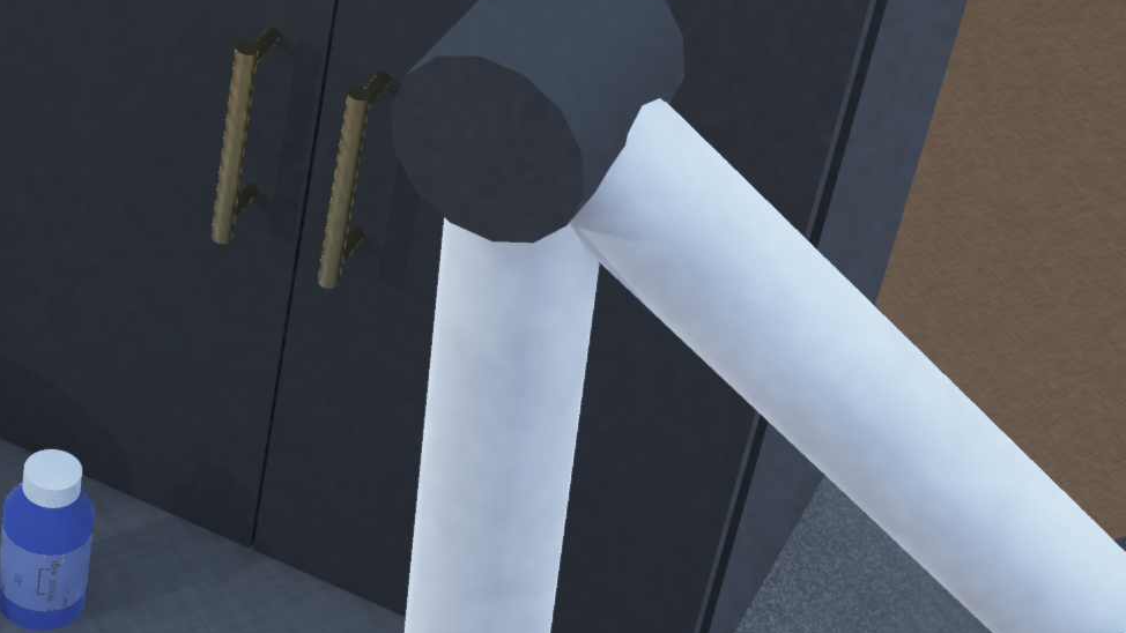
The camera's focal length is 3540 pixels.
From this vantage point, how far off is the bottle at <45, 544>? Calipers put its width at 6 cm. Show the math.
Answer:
Actual size ≈ 6.0 cm (your figure)
Edges: (2, 535), (90, 544)
Size in pixels = √((90 − 2)² + (544 − 535)²) = 88 px
Depth = focal length × actual size / size in pixels = 3540 × 6.0 / 88 = 241.4 cm
